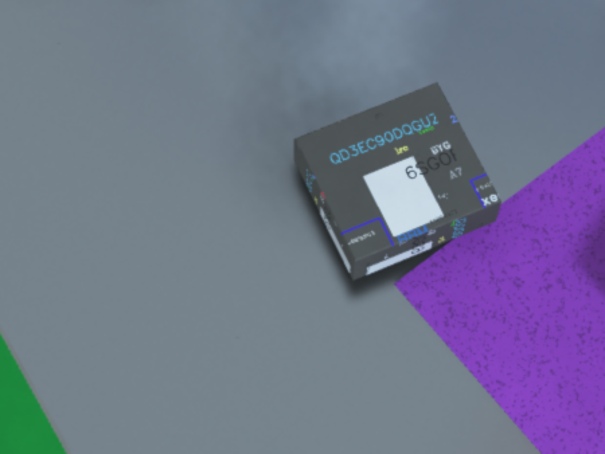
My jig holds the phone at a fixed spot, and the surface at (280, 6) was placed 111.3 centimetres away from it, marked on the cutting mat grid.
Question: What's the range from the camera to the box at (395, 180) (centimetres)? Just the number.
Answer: 102.4

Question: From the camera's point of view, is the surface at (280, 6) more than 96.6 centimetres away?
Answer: Yes

